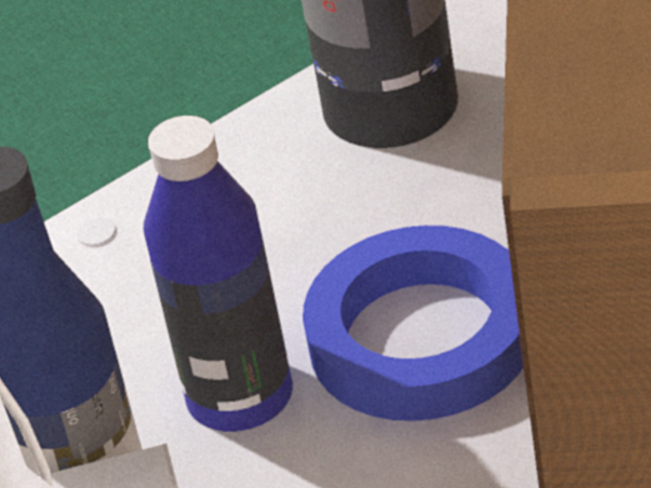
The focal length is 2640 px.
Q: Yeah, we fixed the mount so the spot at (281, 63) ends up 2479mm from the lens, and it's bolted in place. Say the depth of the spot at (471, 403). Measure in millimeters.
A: 1136
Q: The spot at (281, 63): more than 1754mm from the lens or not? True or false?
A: True
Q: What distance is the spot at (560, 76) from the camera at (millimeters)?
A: 911
